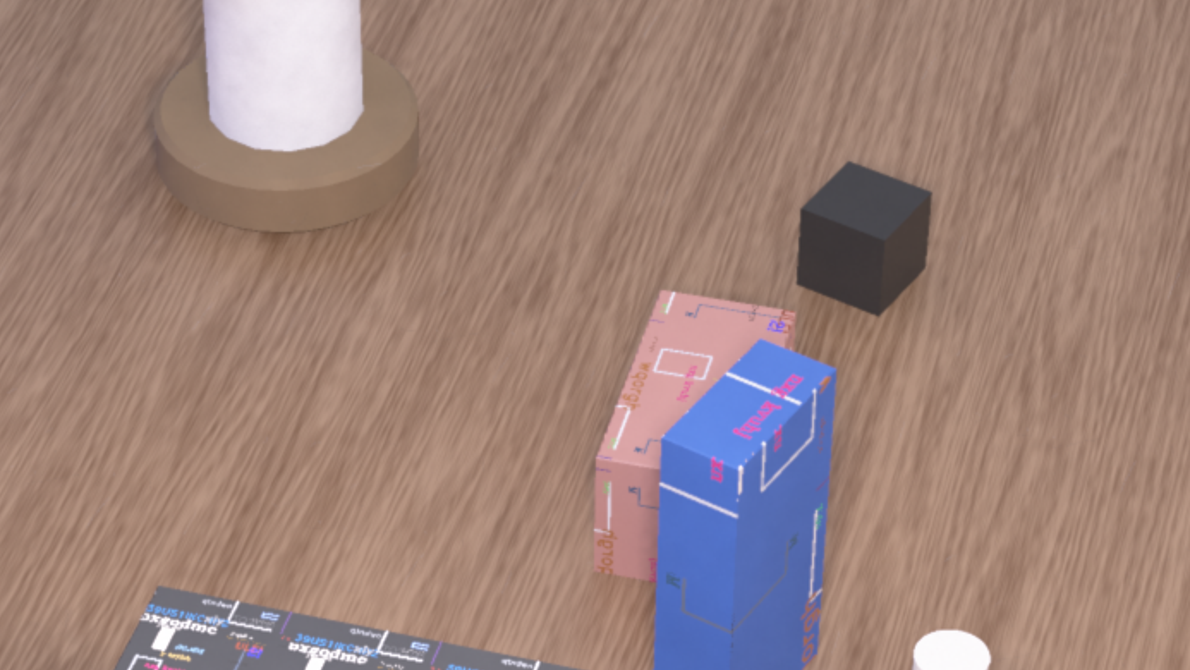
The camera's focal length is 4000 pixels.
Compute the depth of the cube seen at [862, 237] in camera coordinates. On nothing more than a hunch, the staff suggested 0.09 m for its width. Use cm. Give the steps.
Real size ≈ 7.1 cm
Endpoints: (800, 215), (924, 261)
Apparent size = √((924 - 800)² + (261 - 215)²) = 132 px
Depth = focal length · real size / apparent size = 4000 · 7.1 / 132 = 215.2 cm
